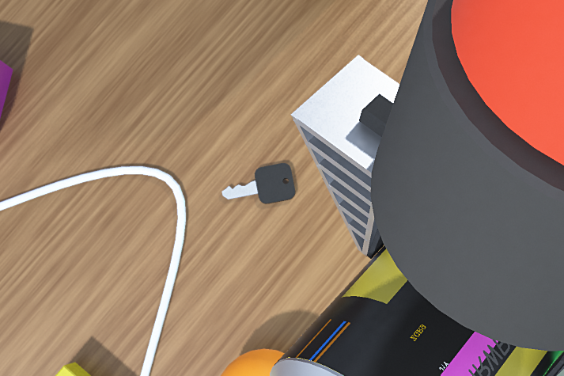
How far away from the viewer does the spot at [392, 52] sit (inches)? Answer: 24.5
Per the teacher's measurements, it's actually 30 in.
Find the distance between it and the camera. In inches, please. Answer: 30
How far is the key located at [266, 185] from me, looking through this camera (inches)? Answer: 29.5
